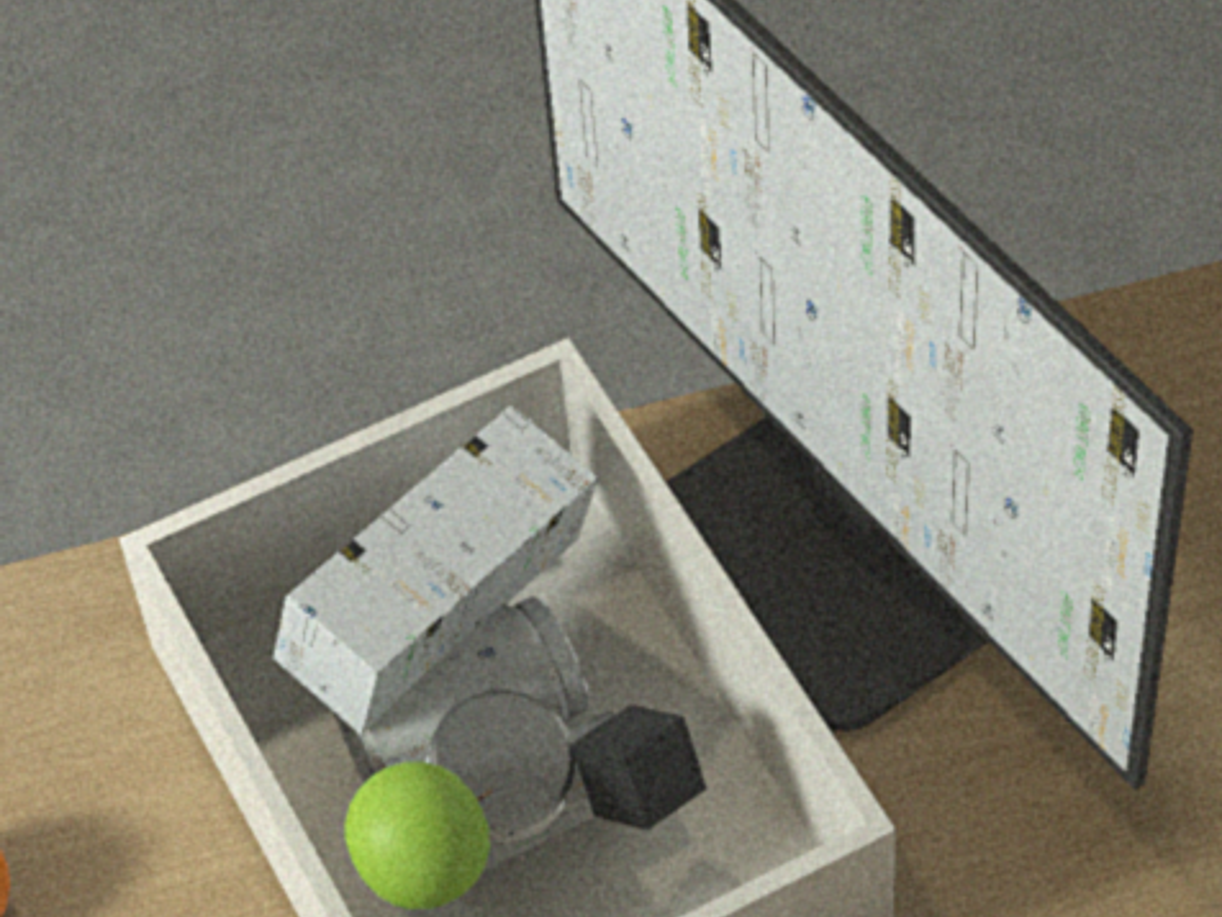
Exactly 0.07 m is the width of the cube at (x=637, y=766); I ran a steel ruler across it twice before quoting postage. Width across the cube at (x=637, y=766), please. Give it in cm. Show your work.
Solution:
Real span = 7.0 cm, as given
There's nothing to calculate: the width is 7.0 cm.
